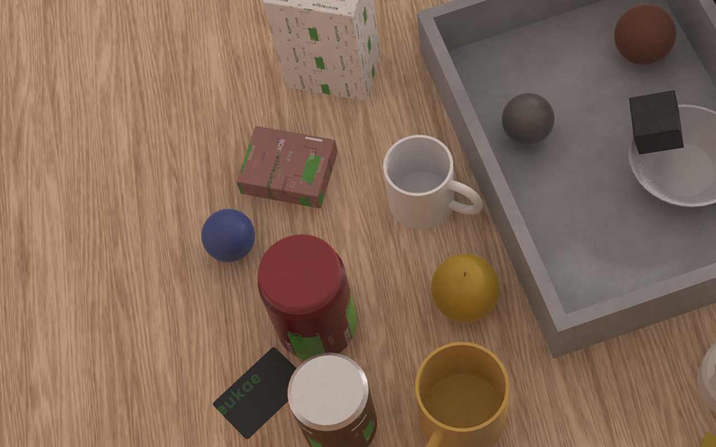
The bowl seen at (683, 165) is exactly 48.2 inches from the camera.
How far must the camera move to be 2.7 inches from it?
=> 45.5 inches
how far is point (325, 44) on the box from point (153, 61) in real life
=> 9.8 inches
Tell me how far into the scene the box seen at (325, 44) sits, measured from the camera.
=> 48.2 inches
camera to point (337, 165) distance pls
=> 50.1 inches
